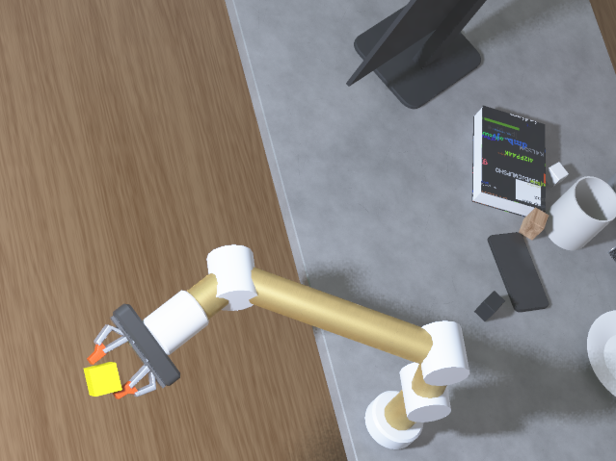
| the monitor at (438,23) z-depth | 3.45 m |
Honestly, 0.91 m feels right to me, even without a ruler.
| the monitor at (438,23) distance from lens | 3.45 m |
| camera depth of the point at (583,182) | 3.47 m |
